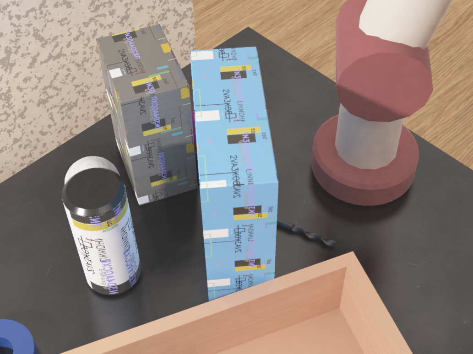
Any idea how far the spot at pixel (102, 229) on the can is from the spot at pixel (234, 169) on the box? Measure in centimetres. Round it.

Around 15 centimeters, point to point.

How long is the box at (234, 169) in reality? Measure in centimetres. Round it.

21 centimeters end to end.

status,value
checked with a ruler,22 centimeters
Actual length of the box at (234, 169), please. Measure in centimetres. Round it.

The answer is 22 centimeters.

